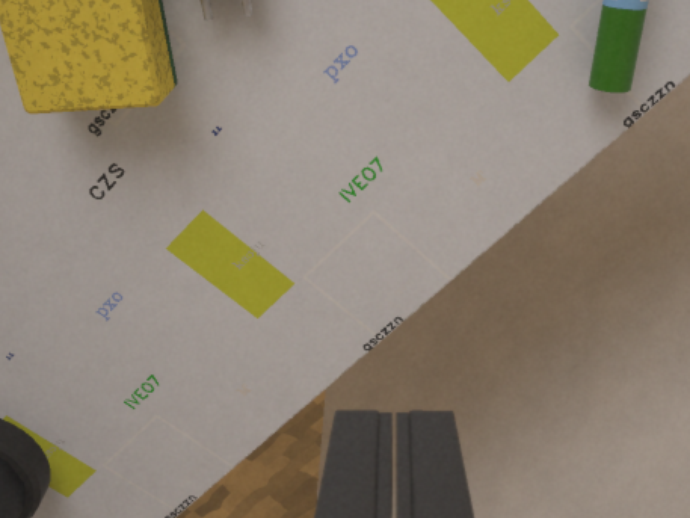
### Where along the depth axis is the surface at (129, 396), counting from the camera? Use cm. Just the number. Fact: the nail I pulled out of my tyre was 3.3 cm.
47.8

